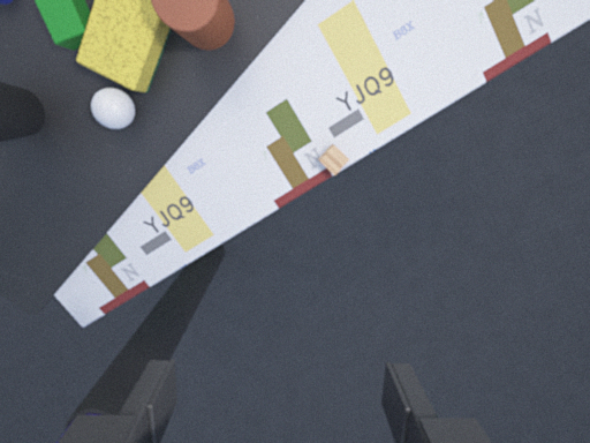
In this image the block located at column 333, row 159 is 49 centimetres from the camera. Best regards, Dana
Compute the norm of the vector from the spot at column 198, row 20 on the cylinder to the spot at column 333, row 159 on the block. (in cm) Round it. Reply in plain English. 23 centimetres
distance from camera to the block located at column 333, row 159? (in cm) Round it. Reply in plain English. 49 centimetres, as you mentioned.
